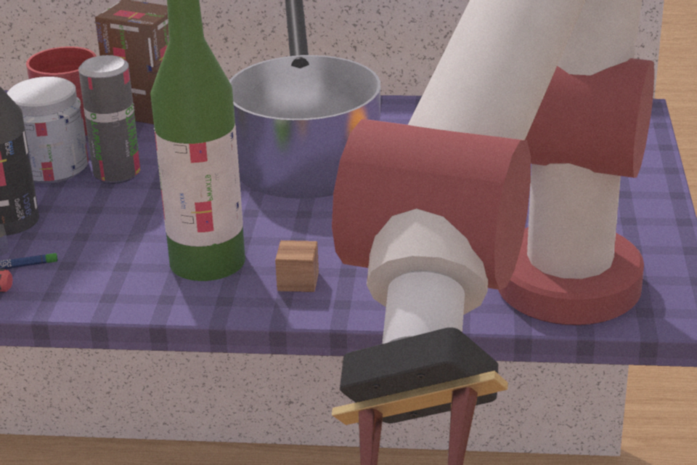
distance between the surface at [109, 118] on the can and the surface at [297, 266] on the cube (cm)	31
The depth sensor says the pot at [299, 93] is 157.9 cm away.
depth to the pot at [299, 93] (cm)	157.9
